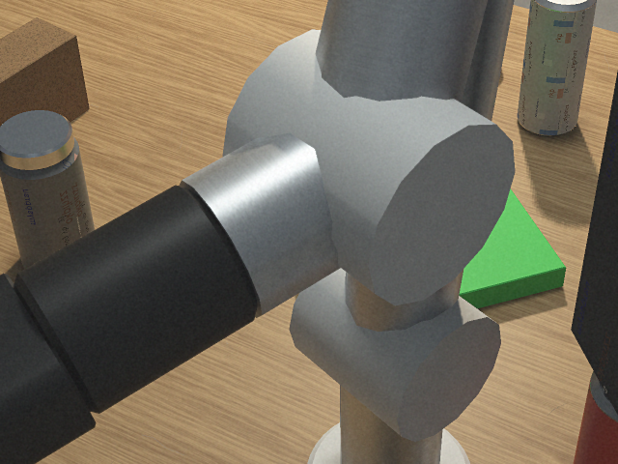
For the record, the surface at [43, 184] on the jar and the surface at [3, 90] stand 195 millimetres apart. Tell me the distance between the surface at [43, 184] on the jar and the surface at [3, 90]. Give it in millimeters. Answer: 195
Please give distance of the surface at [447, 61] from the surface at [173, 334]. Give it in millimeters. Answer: 164
